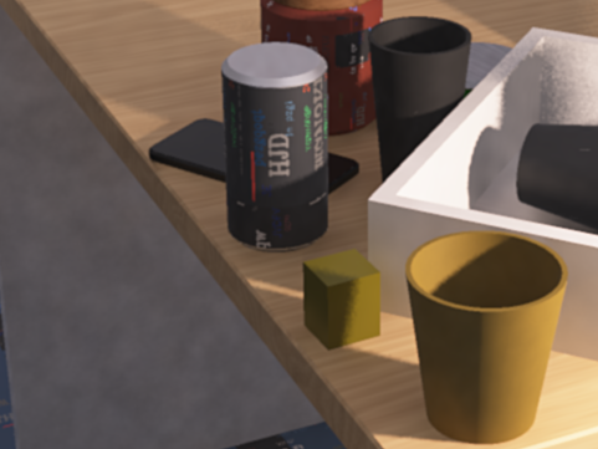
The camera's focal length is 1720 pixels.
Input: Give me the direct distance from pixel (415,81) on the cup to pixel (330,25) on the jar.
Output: Around 119 millimeters.
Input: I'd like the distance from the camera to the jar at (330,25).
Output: Around 1219 millimeters.
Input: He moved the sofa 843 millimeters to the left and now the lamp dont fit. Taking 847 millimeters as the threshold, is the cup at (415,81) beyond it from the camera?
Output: Yes.
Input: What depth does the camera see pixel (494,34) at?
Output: Around 1439 millimeters.
